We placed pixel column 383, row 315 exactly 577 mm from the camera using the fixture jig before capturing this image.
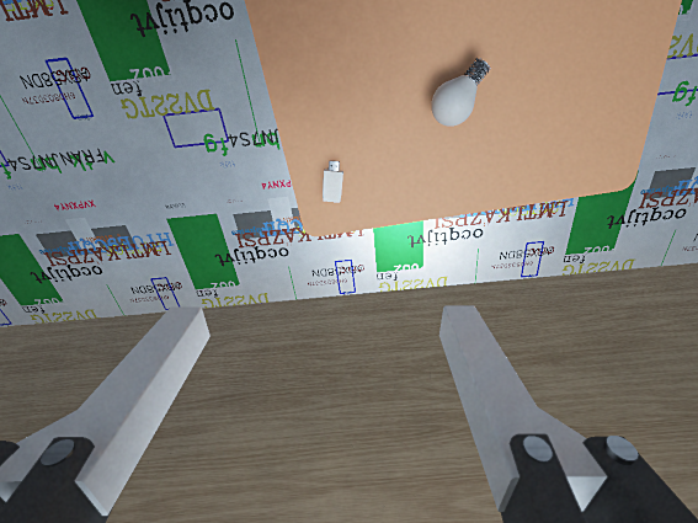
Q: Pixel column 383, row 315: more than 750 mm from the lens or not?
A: No
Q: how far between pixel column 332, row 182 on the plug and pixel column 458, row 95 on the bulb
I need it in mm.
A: I get 101 mm.
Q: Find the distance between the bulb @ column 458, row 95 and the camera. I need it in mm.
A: It's 196 mm away.
